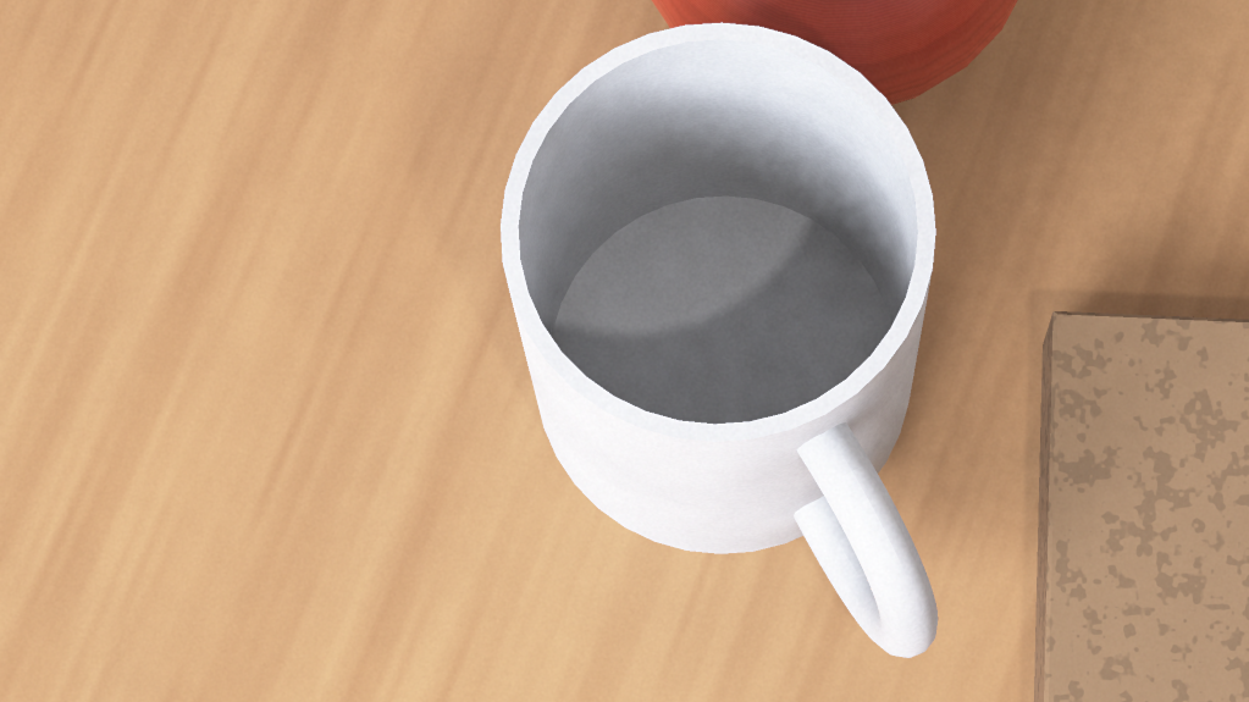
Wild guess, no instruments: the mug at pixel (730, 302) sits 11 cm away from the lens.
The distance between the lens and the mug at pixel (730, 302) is 71.5 cm.
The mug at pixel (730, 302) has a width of 6.7 cm.
